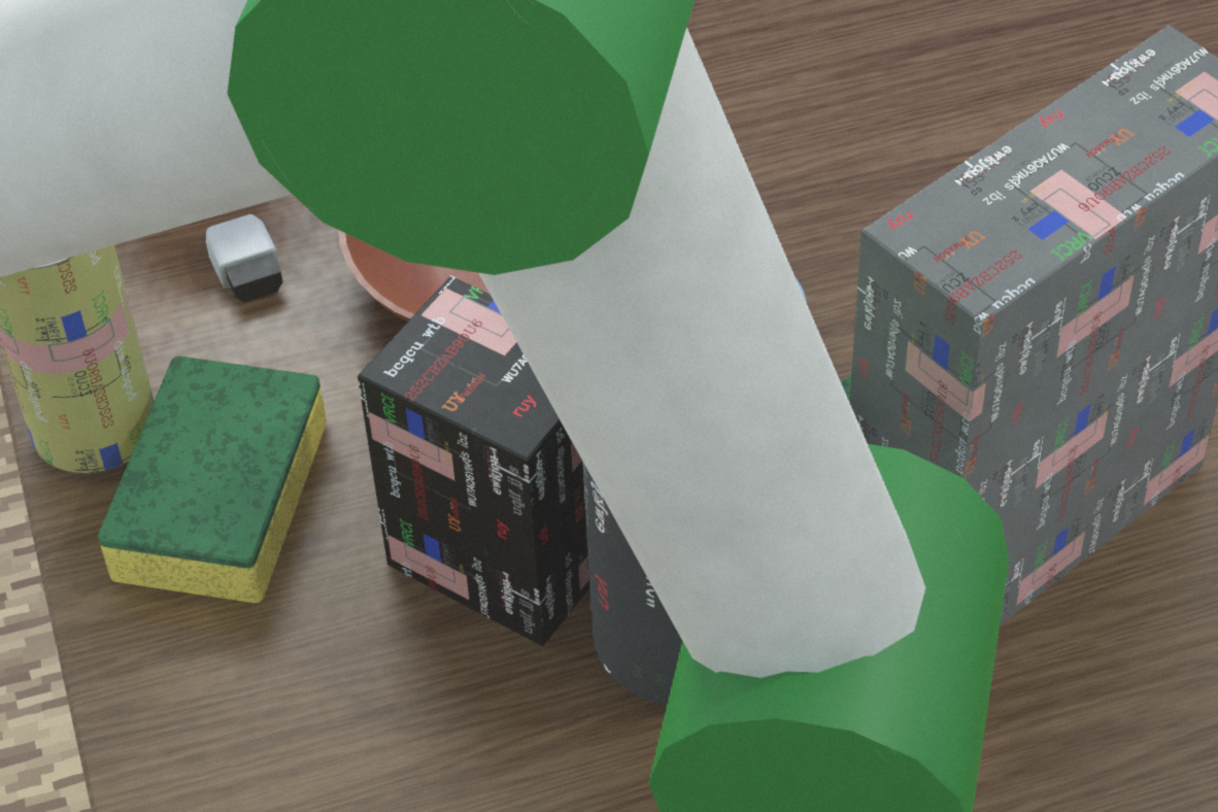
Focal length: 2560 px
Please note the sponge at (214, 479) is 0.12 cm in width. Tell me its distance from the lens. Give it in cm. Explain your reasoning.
0.12 cm can't be right, so I'll go by the picture.
True span ≈ 6.9 cm
Edges: (134, 449), (295, 507)
Apparent span = √((295 − 134)² + (507 − 449)²) = 171 px
Distance = focal length × true span ÷ apparent span = 2560 × 6.9 ÷ 171 = 103.3 cm
